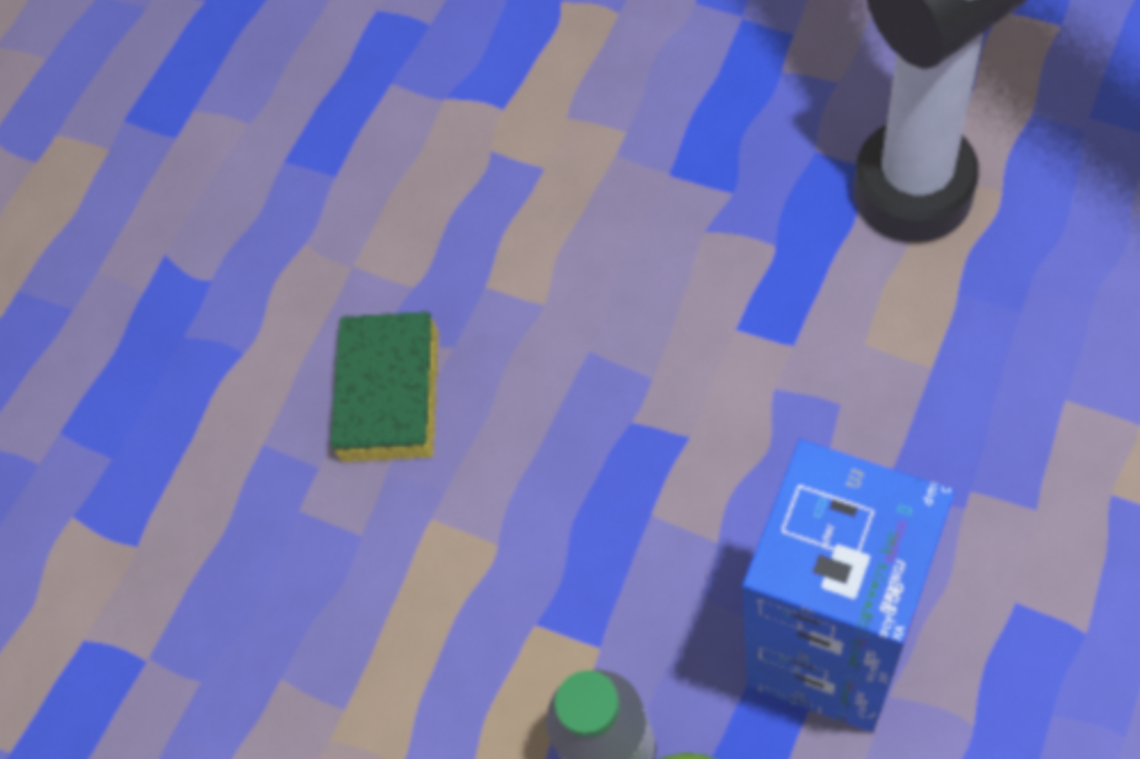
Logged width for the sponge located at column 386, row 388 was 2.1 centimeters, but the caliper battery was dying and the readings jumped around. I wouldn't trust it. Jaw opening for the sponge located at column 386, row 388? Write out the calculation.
Distance from the camera ≈ 86.4 cm
Endpoints: (335, 385), (435, 389)
Size in the image = √((435 − 335)² + (389 − 385)²) = 100 px
Focal length ≈ 1410 px
True size = distance from the camera × size in the image / focal length = 86.4 × 100 / 1410 = 6.1 cm
